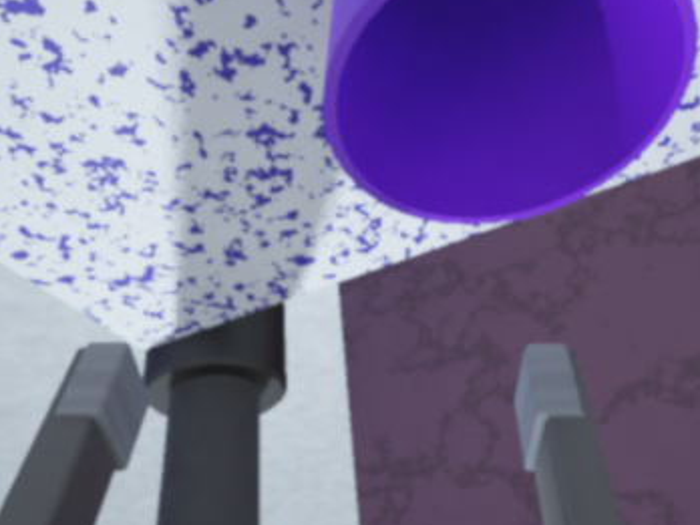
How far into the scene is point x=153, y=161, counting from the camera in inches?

Approximately 12 inches

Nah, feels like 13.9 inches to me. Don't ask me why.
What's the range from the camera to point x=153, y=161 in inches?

Approximately 12 inches

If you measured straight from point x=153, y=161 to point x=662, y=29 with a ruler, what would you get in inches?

Approximately 8.7 inches

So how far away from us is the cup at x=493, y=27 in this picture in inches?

Approximately 8.6 inches

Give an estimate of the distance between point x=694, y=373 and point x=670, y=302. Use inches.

Approximately 2.9 inches

